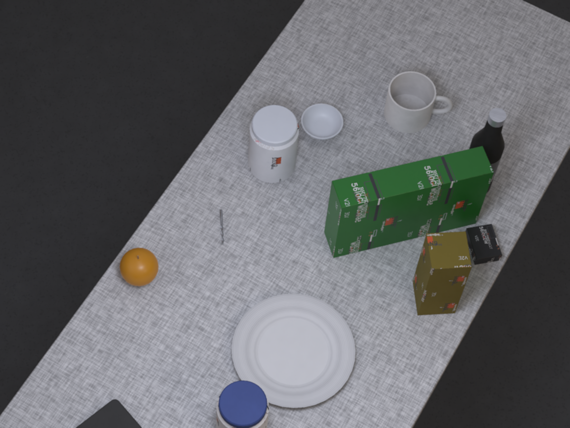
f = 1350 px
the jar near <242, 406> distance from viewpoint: 2.19 m.
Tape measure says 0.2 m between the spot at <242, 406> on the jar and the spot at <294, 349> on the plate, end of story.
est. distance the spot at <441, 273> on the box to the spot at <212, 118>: 1.28 m.
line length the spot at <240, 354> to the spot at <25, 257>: 1.02 m.
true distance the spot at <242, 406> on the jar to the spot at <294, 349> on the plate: 0.2 m.
